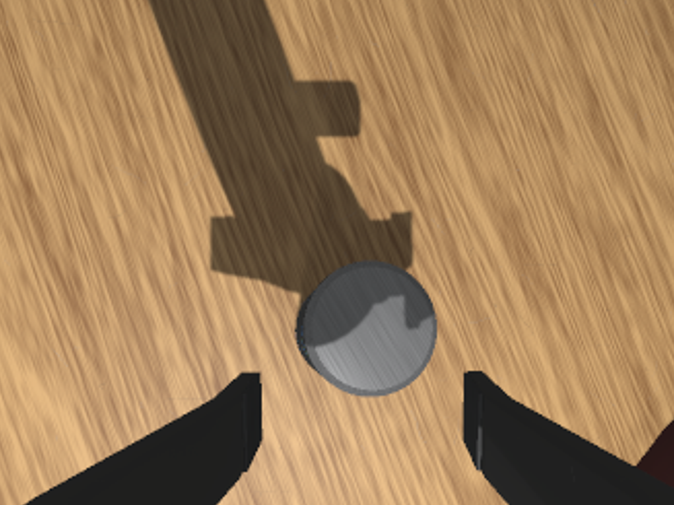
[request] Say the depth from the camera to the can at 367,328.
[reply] 26.4cm
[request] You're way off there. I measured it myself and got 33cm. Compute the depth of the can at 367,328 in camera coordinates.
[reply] 33cm
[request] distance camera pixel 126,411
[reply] 43.1cm
